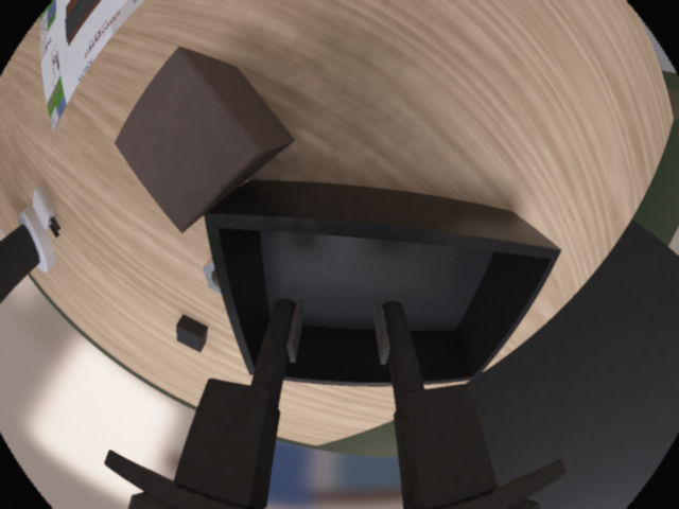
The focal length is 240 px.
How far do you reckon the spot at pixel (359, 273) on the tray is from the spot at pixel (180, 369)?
25.8cm
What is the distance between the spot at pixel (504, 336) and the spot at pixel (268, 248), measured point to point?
14cm
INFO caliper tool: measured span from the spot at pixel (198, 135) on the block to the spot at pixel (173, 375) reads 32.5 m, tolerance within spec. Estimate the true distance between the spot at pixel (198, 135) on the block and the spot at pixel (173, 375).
About 32.5cm, going by the photo. Is 32.5 m a typo?
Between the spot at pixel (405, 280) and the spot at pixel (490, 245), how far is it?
6.6cm
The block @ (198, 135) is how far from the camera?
5.5cm
